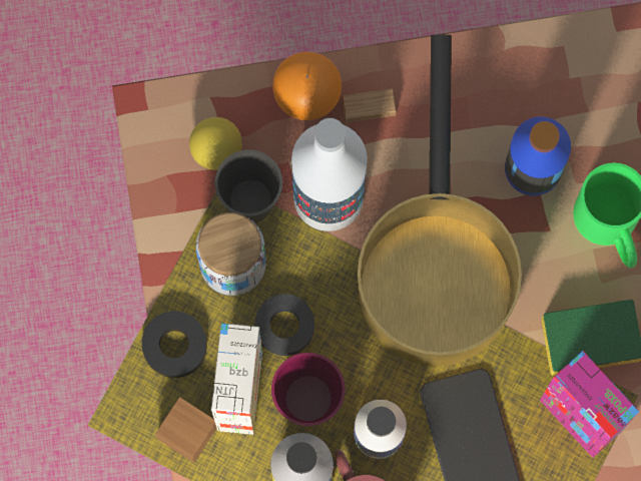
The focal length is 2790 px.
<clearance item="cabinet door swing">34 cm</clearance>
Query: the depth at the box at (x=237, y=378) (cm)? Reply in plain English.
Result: It's roughly 279 cm from the lens.
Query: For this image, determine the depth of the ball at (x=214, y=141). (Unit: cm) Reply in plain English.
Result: 296 cm from the camera.
